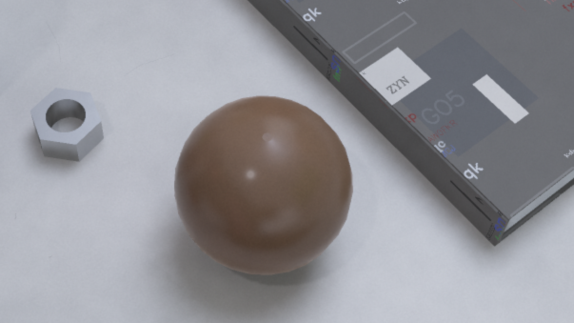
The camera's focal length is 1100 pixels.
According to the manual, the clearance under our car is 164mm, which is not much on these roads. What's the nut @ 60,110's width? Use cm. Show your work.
Distance from the camera: about 44.6 cm
Opposite edges: (37, 134), (98, 114)
Size in the image = sqrt((98 - 37)^2 + (134 - 114)^2) = 64 px
True size = distance from the camera * size in the image / focal length = 44.6 * 64 / 1100 = 2.6 cm
